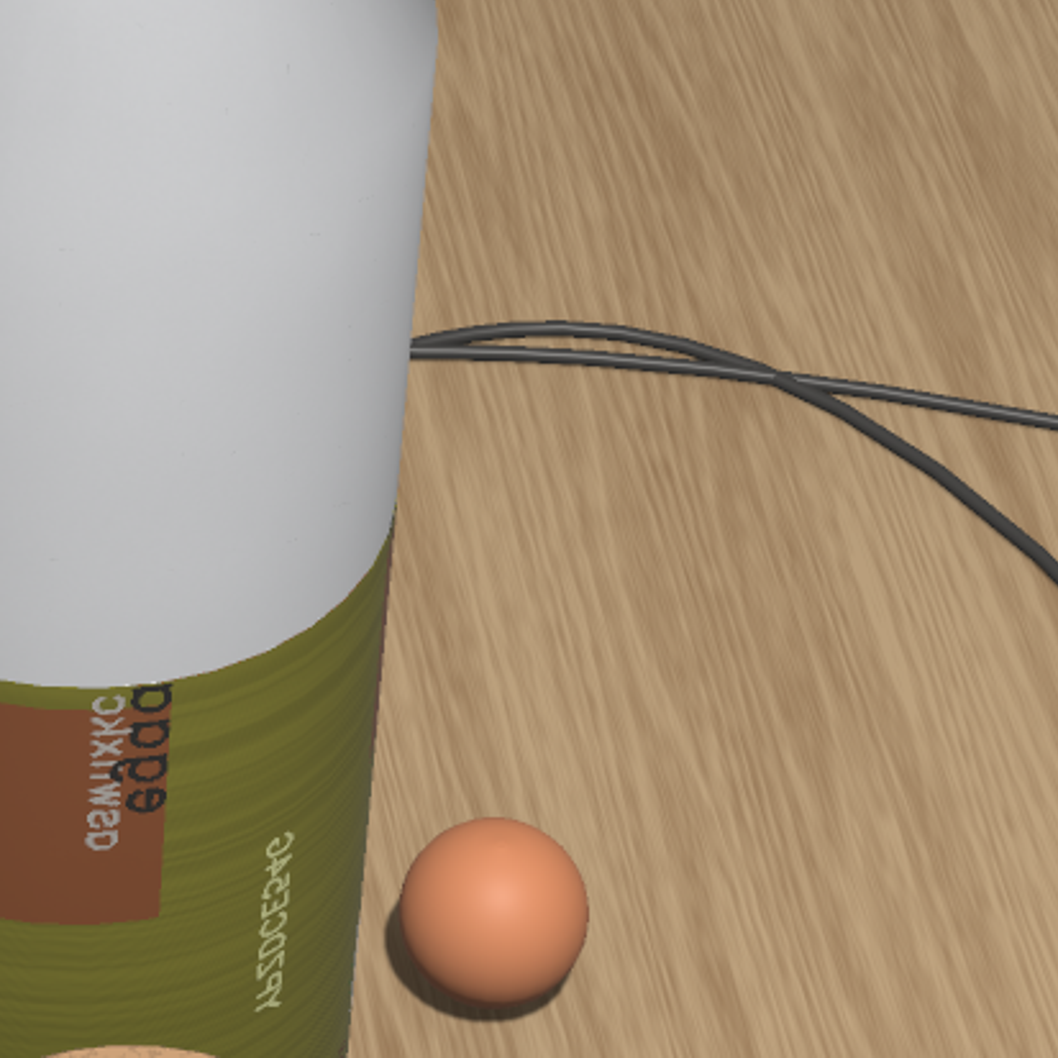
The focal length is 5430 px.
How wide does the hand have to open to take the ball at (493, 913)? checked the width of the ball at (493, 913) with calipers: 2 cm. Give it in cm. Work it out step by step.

Real span = 2.0 cm (as stated)
Answer: 2.0 cm
